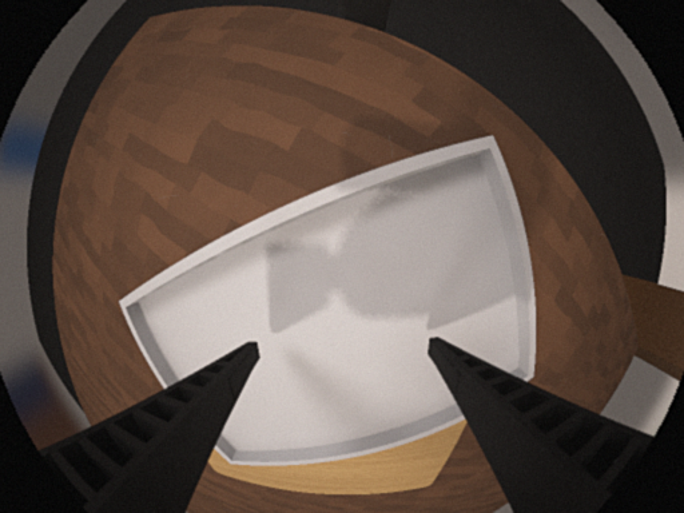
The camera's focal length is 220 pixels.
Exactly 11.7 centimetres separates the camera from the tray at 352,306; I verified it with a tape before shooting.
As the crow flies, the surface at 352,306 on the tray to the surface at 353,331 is 1.5 centimetres.
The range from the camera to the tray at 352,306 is 11.7 centimetres.
